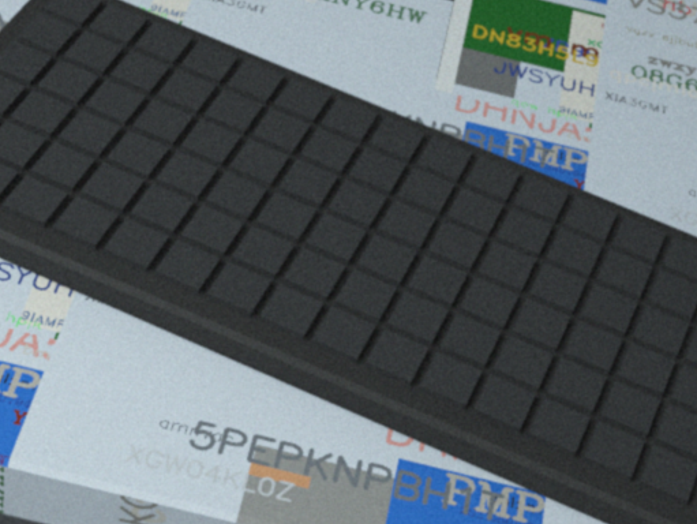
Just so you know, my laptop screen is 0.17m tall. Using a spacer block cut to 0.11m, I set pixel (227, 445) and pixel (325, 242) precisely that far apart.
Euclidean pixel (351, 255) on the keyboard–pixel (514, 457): 0.12m.
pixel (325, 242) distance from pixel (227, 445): 0.11m.
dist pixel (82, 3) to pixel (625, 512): 0.37m.
